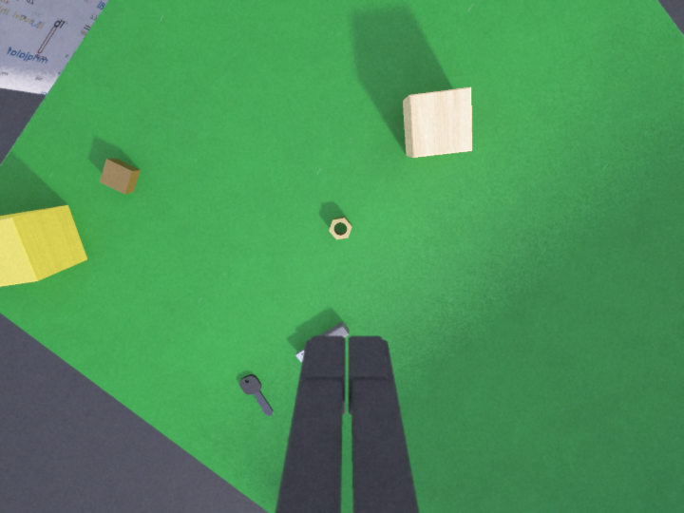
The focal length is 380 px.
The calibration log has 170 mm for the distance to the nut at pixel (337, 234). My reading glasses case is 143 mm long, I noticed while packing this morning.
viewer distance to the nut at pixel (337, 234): 170 mm
